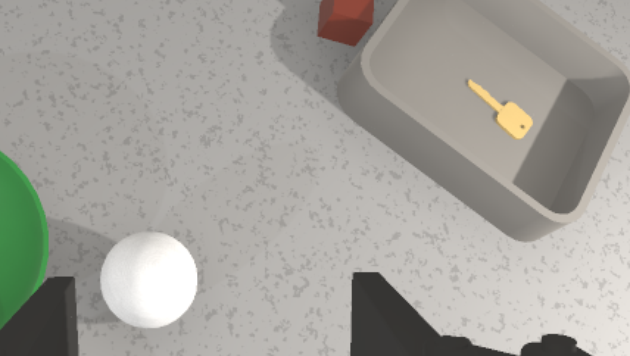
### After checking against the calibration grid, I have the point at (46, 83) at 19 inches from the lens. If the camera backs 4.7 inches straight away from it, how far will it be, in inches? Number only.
23.7

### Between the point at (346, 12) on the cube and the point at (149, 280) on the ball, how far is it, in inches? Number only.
10.1

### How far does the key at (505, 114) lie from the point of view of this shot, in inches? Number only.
24

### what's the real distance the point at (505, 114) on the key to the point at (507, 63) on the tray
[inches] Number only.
1.9

